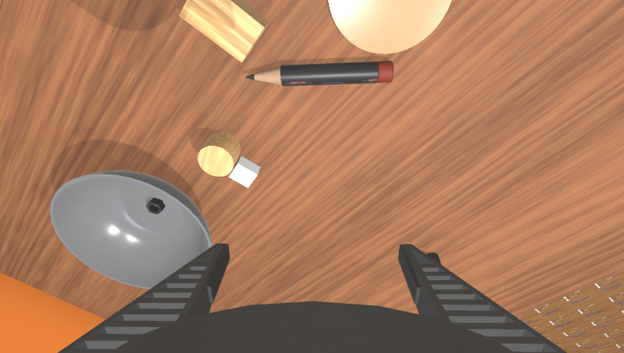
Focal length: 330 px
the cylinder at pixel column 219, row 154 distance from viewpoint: 306 mm.
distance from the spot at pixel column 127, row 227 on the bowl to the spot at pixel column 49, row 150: 116 mm.
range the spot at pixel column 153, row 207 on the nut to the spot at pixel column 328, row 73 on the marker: 253 mm.
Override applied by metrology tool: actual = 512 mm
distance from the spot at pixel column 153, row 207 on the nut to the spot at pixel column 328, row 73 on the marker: 512 mm.
